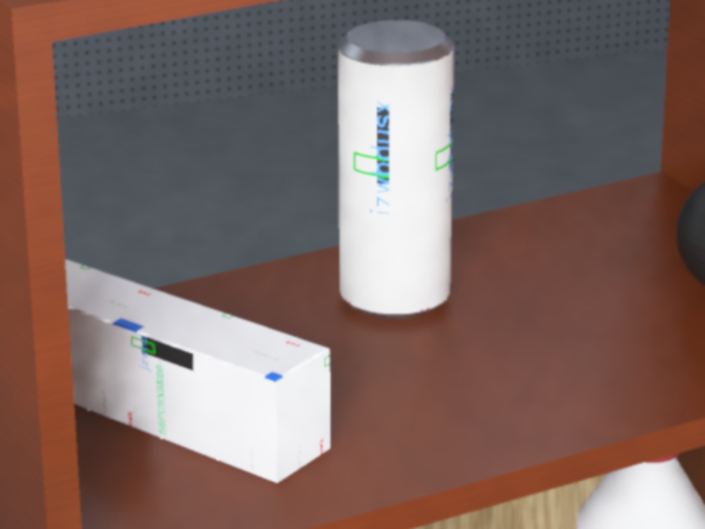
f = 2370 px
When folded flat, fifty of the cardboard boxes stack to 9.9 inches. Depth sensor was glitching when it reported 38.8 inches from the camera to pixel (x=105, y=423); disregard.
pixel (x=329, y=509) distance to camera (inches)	38.2
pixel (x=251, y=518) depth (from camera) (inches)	38
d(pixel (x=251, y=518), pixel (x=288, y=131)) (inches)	121.1
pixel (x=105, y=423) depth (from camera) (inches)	40.8
